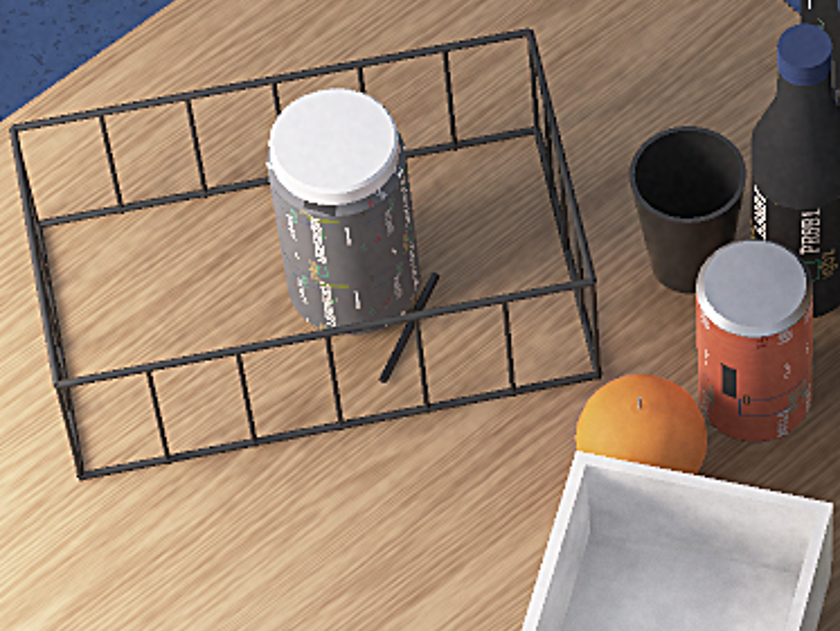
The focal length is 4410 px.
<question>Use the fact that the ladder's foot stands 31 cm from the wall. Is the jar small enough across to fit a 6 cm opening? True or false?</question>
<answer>false</answer>
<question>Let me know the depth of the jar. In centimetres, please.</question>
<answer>249 cm</answer>
